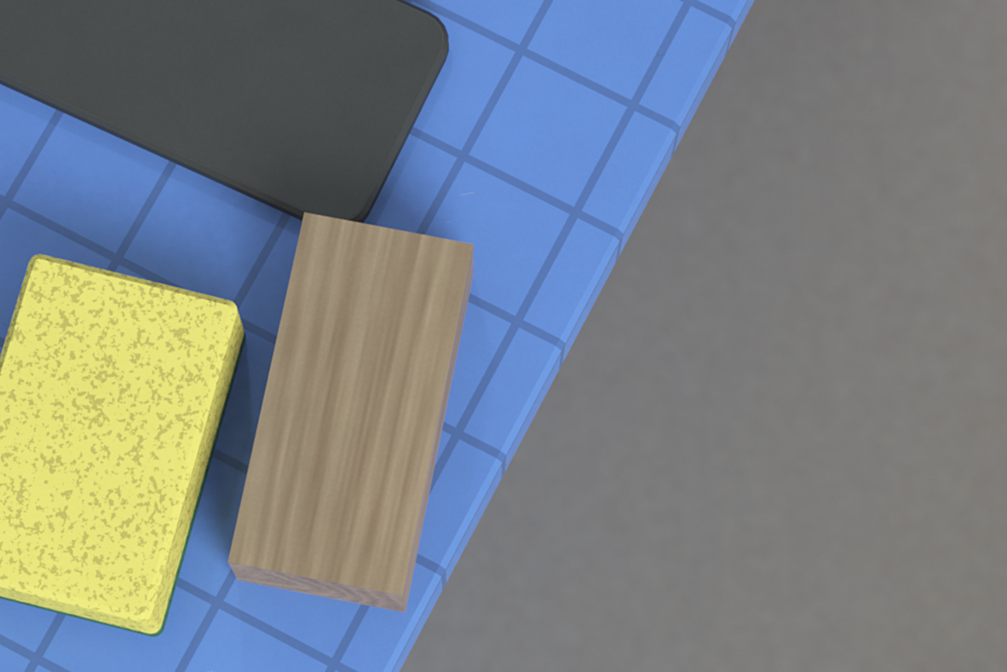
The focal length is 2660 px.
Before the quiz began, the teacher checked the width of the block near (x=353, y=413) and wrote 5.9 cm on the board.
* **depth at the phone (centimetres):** 93.1
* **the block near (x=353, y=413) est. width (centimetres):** 5.9
